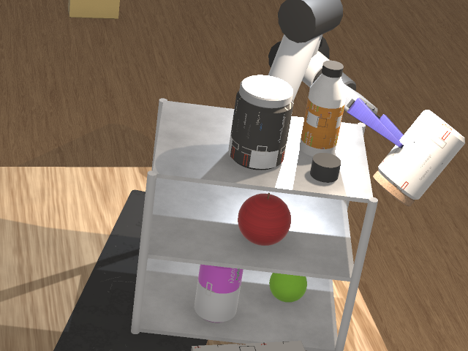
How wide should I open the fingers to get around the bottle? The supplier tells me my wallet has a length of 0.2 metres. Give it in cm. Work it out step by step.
Depth ≈ 167.8 cm
Edges: (306, 105), (342, 112)
Size in pixels = √((342 − 306)² + (112 − 105)²) = 37 px
Focal length ≈ 1150 px
Actual size = depth × size in pixels / focal length = 167.8 × 37 / 1150 = 5.4 cm
